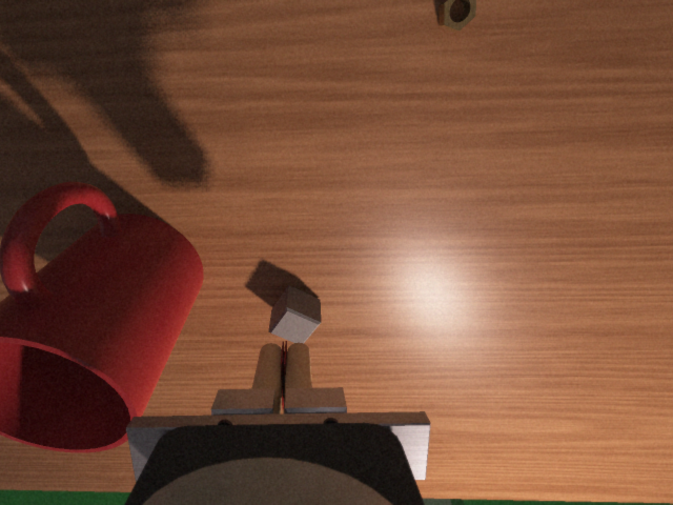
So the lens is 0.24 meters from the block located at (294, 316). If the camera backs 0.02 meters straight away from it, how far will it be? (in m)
0.26

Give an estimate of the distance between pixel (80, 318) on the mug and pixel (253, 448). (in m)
0.104

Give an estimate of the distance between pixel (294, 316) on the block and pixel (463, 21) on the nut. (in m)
0.202

